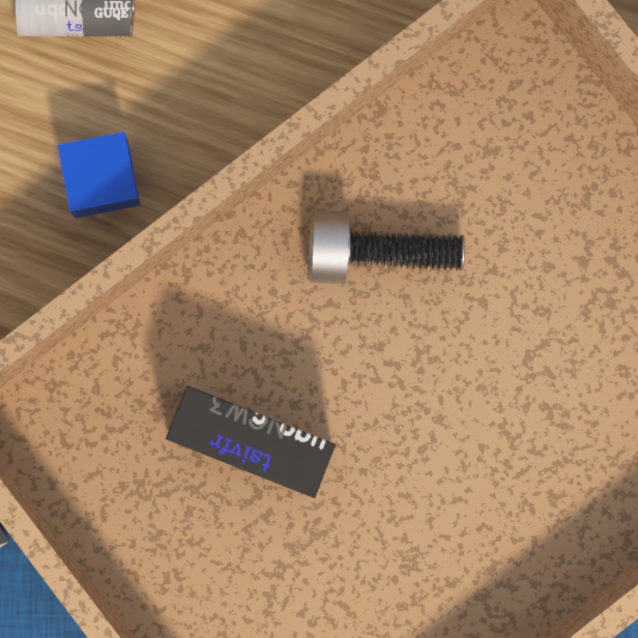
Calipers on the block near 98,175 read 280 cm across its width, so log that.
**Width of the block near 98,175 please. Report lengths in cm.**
About 4 cm, going by the photo. Is 280 cm a typo?

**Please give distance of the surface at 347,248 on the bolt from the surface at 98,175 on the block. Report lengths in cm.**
13 cm

